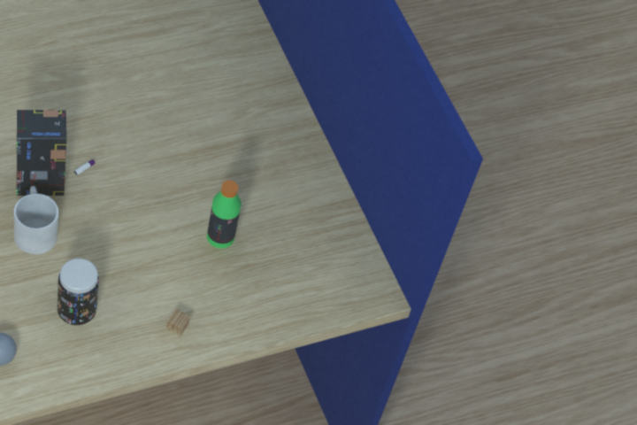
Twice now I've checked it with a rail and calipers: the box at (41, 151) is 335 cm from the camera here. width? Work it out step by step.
Depth ≈ 335.0 cm (as stated)
Endpoints: (17, 152), (65, 152)
Span in the image = 65 − 17 = 48 px
Focal length ≈ 1580 px
Real span = depth × span in the image ÷ focal length = 335.0 × 48 ÷ 1580 = 10.2 cm
